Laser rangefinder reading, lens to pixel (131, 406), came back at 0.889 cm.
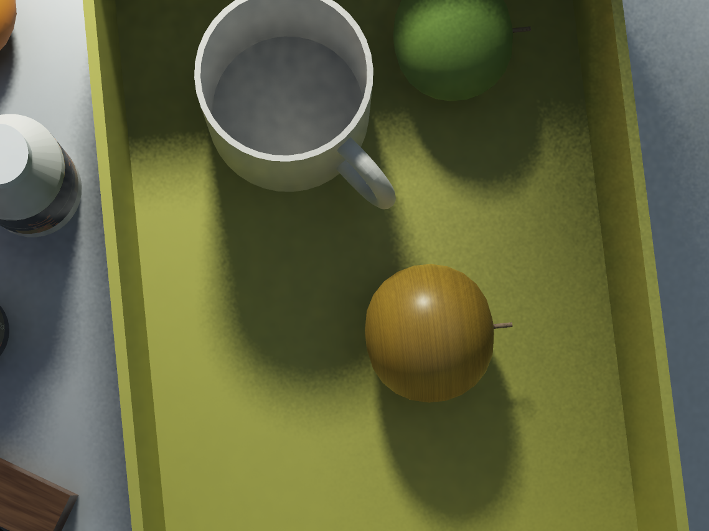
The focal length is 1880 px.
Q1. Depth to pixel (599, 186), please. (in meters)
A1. roughly 1.01m

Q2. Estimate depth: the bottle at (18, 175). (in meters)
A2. roughly 0.91m

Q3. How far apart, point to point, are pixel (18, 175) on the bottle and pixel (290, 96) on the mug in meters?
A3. roughly 0.176m

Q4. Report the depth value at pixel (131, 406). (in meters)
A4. That 0.889 cm doesn't fit this picture. I'd estimate 0.889m.

